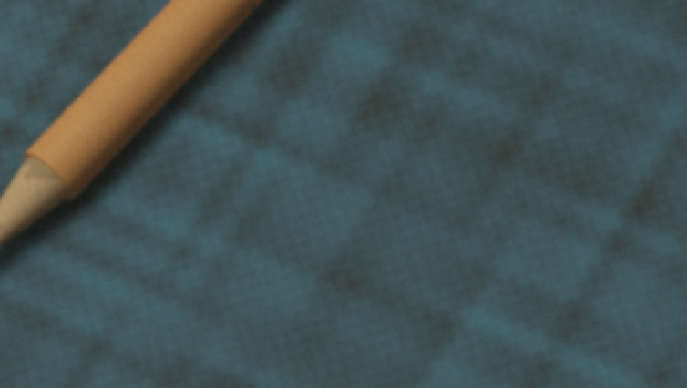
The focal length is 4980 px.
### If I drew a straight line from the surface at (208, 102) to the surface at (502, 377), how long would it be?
58 millimeters

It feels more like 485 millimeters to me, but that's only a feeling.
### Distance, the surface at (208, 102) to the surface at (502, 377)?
58 millimeters

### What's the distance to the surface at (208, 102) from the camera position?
648 millimeters

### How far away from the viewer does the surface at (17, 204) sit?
637 millimeters

